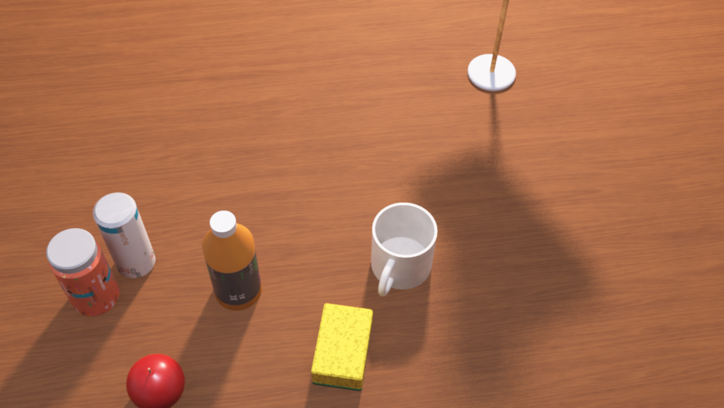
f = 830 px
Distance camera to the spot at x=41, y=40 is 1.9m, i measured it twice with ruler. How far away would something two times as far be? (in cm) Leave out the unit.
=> 380
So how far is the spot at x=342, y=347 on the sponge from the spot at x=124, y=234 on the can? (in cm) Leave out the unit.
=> 42
